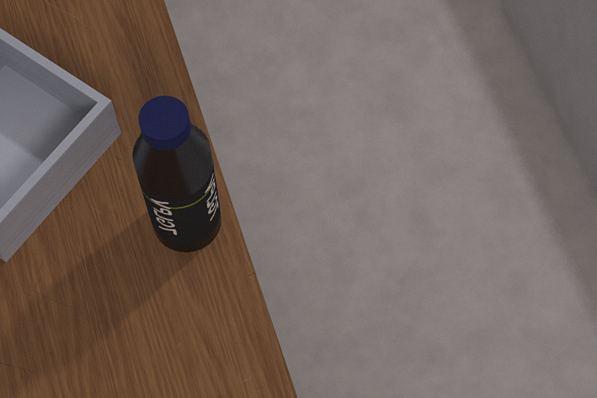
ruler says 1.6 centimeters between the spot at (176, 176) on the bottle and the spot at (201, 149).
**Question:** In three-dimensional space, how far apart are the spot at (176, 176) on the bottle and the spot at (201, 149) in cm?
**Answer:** 1.6 centimeters

